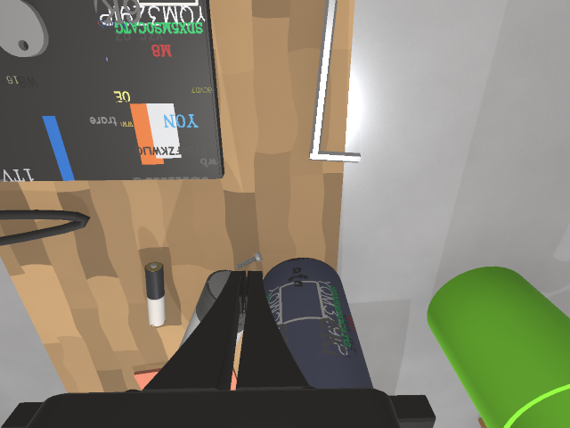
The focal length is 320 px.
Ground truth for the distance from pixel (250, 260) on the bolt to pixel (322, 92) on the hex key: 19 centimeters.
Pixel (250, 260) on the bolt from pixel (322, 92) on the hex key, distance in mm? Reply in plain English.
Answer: The stated value is 190 mm.
